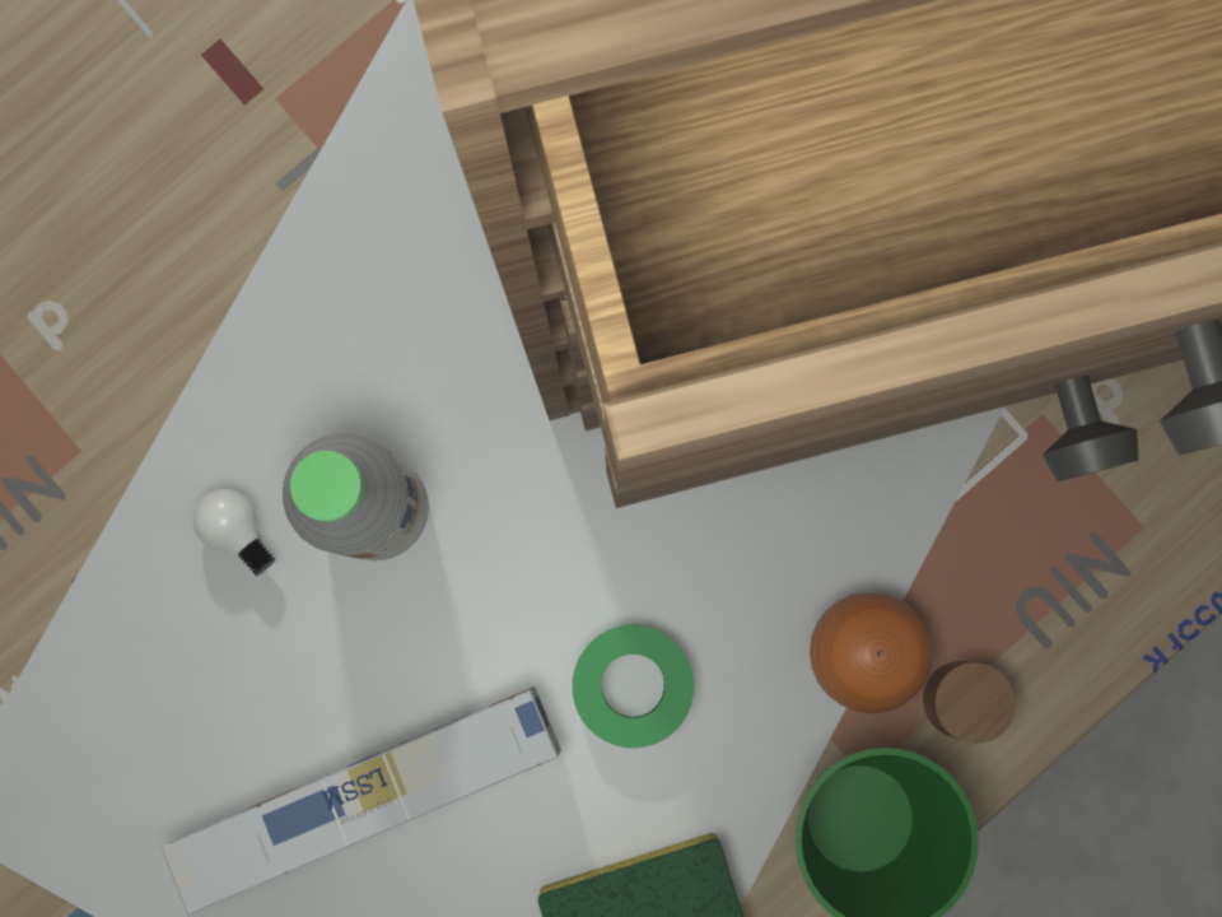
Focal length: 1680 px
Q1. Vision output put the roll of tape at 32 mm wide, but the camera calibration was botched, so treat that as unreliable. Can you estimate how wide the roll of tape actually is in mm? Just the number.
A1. 60

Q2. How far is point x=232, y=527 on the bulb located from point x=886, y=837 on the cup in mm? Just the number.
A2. 365

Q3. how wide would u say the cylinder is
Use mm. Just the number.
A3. 44

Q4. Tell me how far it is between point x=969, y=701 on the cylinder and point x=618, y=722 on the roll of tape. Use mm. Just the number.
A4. 174

